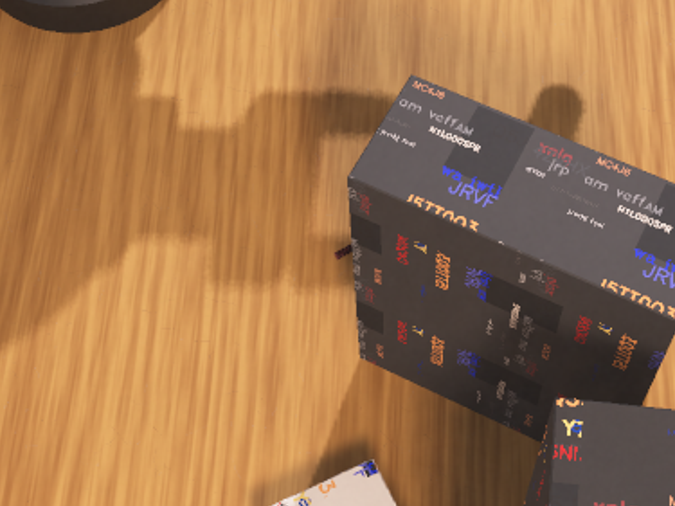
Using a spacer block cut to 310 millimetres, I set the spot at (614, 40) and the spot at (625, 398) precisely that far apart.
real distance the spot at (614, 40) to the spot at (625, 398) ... 310 millimetres
